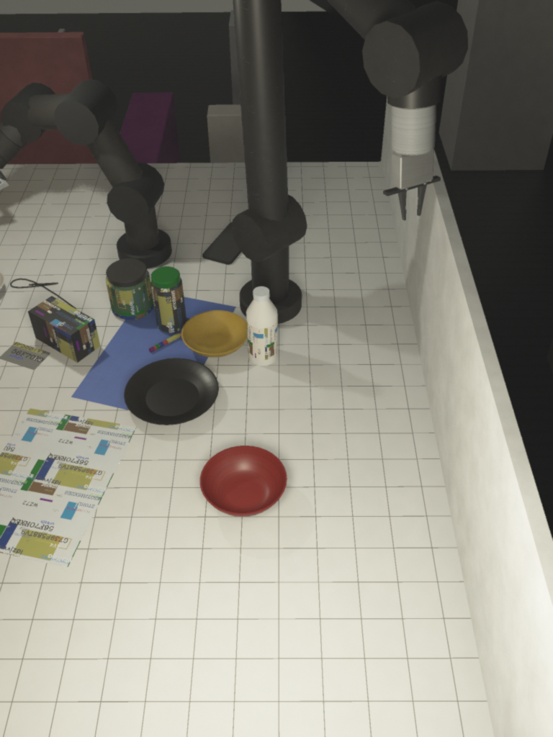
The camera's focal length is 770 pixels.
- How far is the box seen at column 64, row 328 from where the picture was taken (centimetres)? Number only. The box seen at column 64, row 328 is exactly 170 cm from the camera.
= 170
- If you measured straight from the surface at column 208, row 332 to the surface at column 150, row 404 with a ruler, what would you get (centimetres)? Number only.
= 25.4
